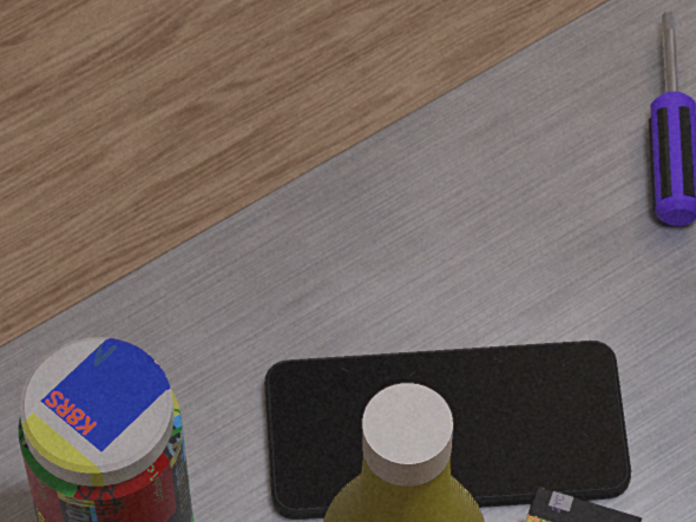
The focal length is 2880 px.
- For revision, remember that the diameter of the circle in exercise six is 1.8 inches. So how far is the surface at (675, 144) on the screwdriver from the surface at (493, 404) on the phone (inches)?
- 5.8 inches
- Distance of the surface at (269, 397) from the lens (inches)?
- 47.6 inches
